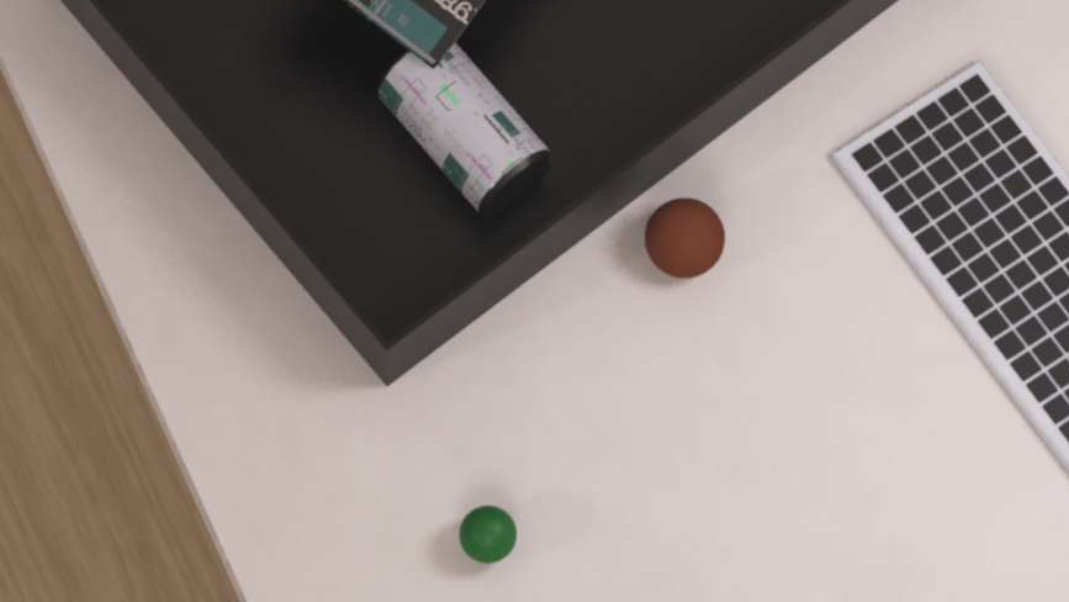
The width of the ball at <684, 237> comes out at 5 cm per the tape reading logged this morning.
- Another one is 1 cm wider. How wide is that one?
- 6 cm
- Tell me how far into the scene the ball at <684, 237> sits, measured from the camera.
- approximately 306 cm
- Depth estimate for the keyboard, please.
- approximately 309 cm
